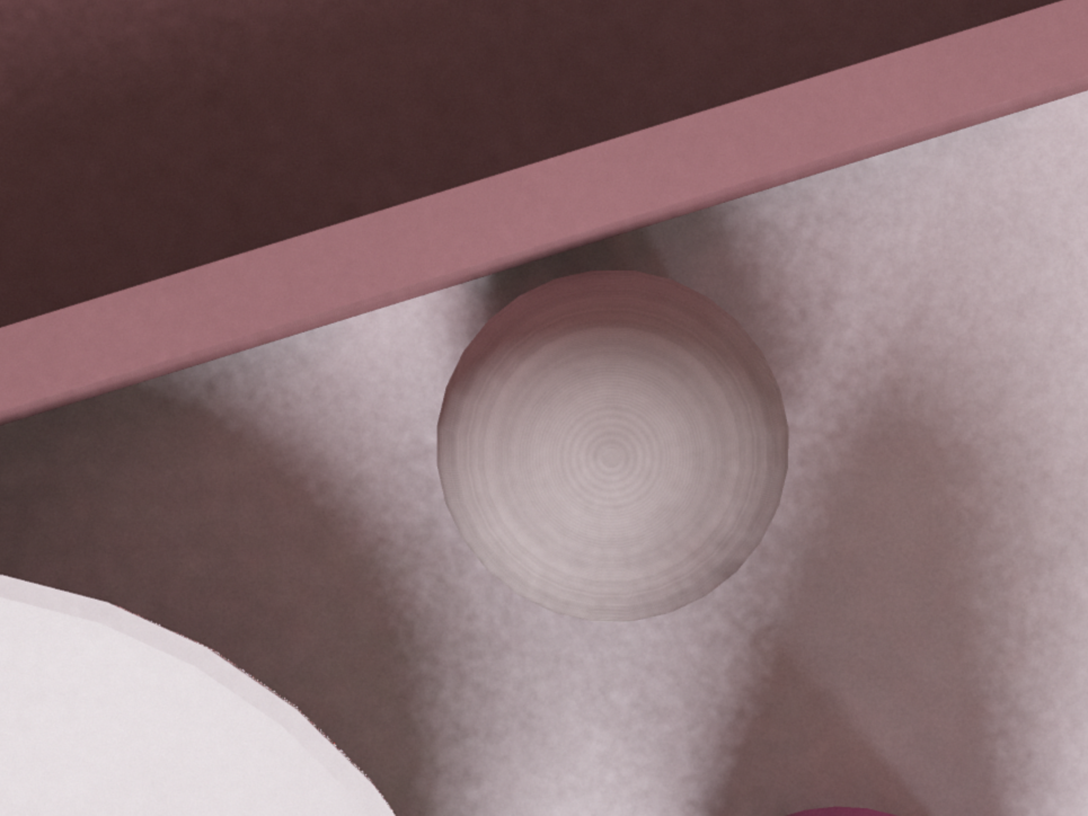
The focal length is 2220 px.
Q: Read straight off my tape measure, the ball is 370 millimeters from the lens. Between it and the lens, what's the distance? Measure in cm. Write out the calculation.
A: Depth ≈ 37.0 cm (as stated)
There's nothing to calculate: the depth is 37.0 cm.
